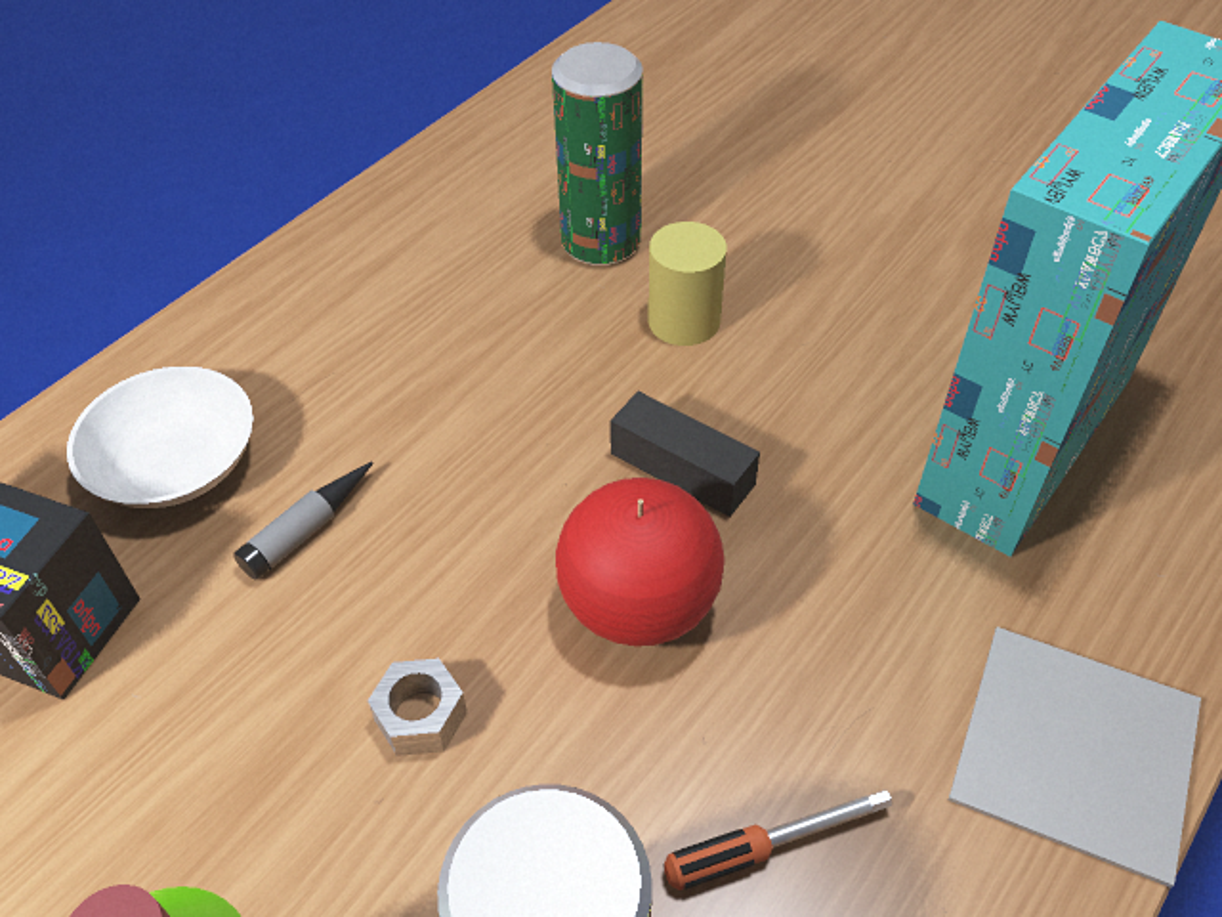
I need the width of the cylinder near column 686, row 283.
43 millimetres
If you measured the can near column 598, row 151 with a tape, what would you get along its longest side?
138 millimetres
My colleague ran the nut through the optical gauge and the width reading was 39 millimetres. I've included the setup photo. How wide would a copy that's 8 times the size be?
312 millimetres
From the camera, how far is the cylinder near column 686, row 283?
681 millimetres
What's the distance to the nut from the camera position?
561 millimetres
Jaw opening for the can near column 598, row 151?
51 millimetres
